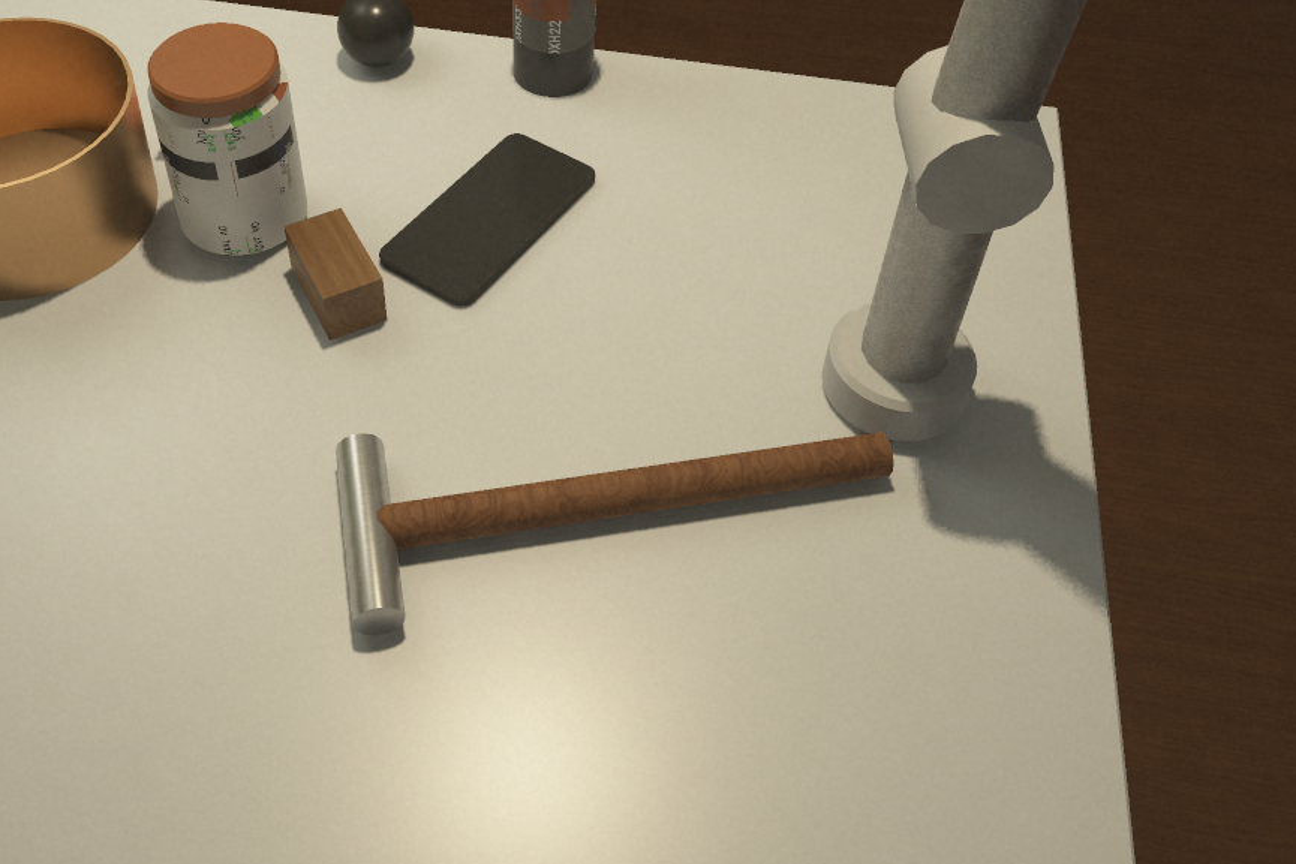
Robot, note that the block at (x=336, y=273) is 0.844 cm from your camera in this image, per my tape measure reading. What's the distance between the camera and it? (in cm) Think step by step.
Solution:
0.844 cm can't be right, so I'll go by the picture.
Physical size: about 7.8 cm
Edges: (308, 219), (365, 327)
Apparent size = sqrt((365 - 308)^2 + (327 - 219)^2) = 122 px
Focal length: about 1370 px
Distance = focal length * physical size / apparent size = 1370 * 7.8 / 122 = 87.6 cm
